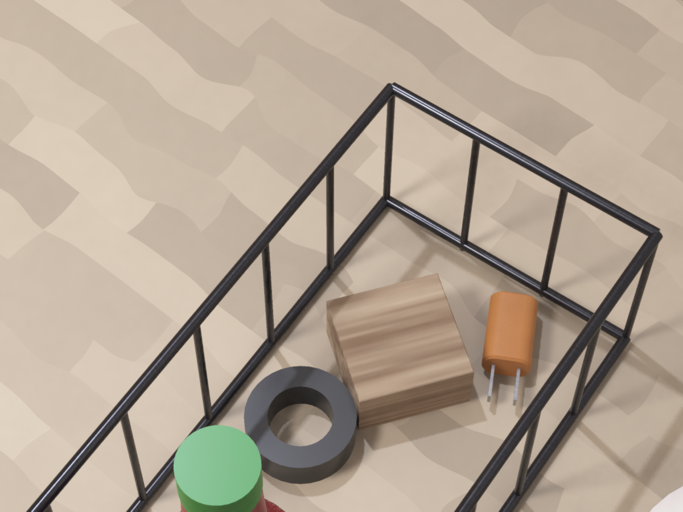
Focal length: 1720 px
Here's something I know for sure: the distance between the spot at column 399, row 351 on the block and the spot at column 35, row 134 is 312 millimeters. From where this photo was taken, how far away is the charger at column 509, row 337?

1073 millimeters

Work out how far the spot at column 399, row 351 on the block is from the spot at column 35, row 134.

312 millimeters

